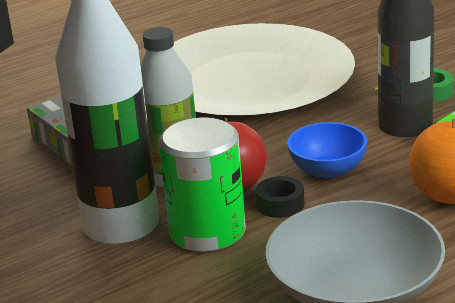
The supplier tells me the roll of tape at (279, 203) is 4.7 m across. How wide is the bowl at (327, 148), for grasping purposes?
About 7.9cm across.
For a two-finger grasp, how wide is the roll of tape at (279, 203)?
It looks closer to 4.7cm, so I'd double-check that 4.7 m.
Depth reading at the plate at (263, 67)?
Roughly 143.3cm from the viewpoint.
